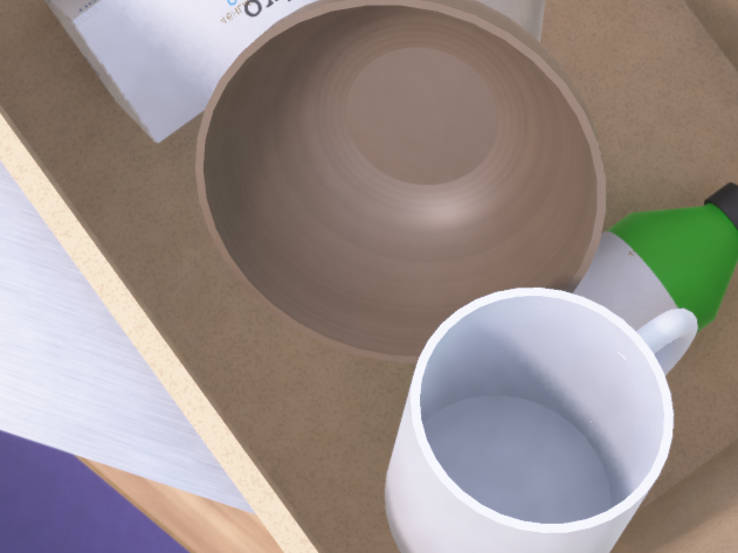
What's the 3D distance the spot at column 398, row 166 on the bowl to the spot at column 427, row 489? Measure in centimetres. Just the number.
14.9

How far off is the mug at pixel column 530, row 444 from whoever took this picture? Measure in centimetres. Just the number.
75.6

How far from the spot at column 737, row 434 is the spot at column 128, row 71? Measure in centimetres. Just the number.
32.4

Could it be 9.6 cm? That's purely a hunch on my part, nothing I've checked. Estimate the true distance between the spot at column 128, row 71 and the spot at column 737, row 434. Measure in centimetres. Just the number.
32.4

